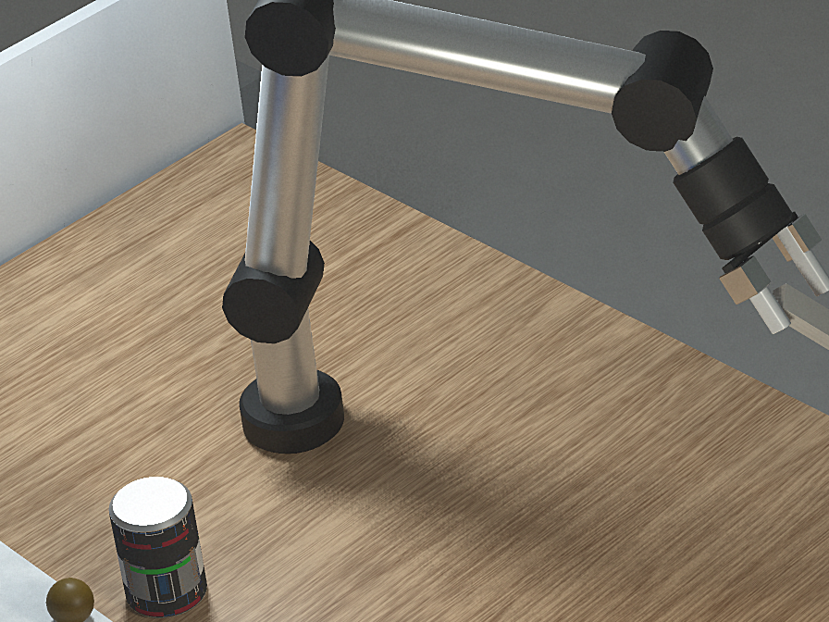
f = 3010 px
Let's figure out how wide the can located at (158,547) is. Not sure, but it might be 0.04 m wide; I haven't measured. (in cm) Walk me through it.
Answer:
Distance ≈ 266.6 cm
Endpoints: (117, 555), (198, 539)
Span in pixels = √((198 - 117)² + (555 - 539)²) = 83 px
True span = distance × span in pixels / focal length = 266.6 × 83 / 3010 = 7.4 cm
